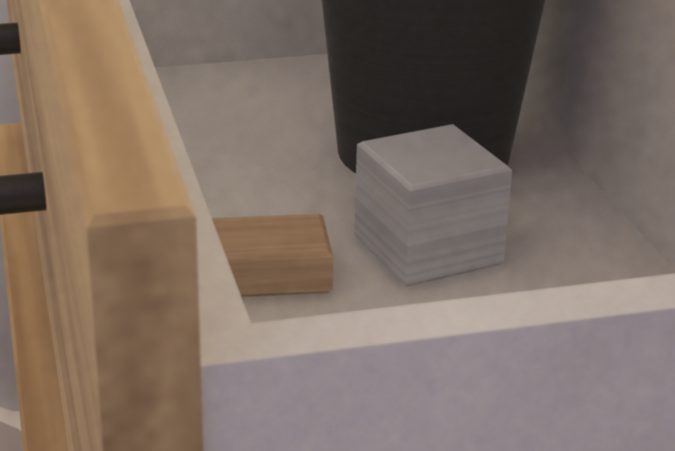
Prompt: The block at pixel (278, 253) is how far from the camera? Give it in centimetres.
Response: Estimated at 35.5 centimeters.

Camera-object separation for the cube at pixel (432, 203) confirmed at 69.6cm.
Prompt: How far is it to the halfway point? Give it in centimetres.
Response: That comes to 34.8 centimeters.

